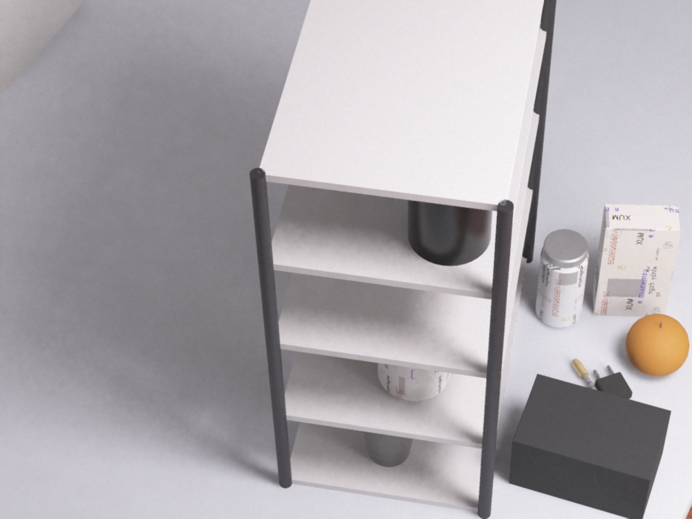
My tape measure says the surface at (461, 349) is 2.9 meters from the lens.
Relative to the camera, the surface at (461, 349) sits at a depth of 2.9 meters.
